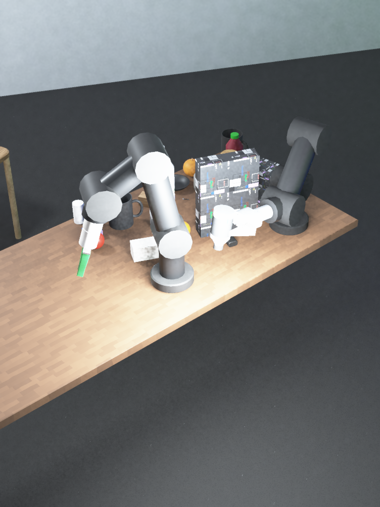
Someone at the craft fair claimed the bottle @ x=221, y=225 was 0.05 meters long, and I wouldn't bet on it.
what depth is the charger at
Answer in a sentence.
Measured from the camera, the charger is 2.92 meters away.
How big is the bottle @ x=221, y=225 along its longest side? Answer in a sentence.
The span of the bottle @ x=221, y=225 along its longest direction is 0.14 meters.
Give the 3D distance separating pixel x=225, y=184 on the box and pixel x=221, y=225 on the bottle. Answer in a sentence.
The direct distance between pixel x=225, y=184 on the box and pixel x=221, y=225 on the bottle works out to 0.32 meters.
